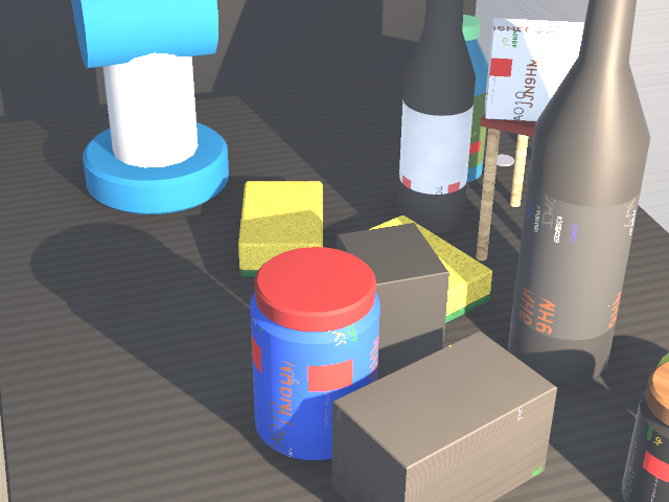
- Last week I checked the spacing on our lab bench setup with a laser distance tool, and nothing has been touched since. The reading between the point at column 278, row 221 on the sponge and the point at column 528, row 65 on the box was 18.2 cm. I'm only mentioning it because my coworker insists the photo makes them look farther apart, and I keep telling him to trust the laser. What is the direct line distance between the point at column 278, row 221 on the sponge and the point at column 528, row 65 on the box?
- 18.2 cm
